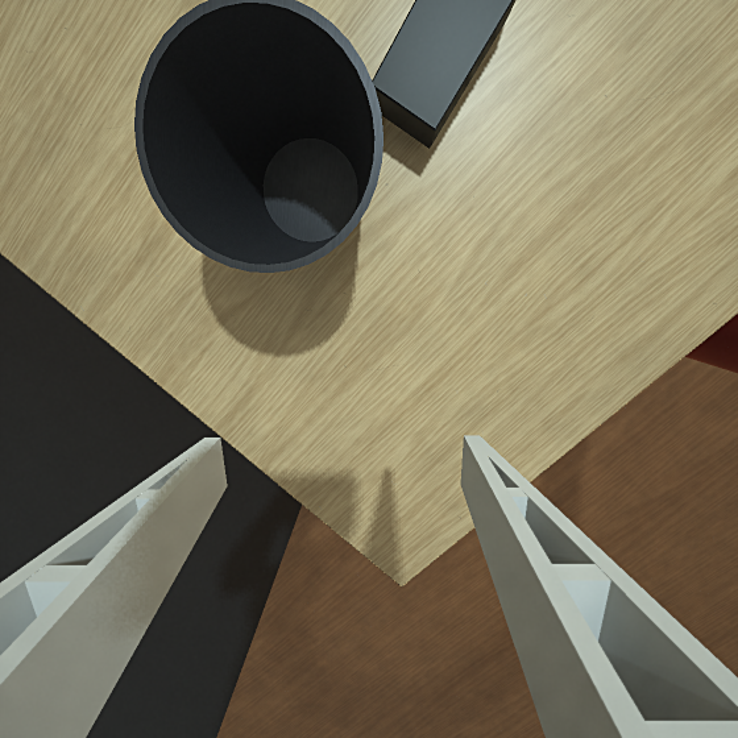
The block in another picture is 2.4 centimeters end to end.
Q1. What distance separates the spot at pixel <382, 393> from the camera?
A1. 25.7 centimeters

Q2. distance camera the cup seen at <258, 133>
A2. 19.6 centimeters

